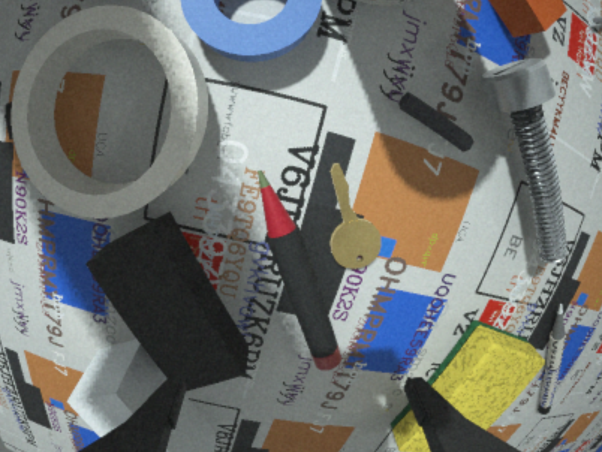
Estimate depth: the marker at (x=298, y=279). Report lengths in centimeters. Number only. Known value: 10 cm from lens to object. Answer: 10
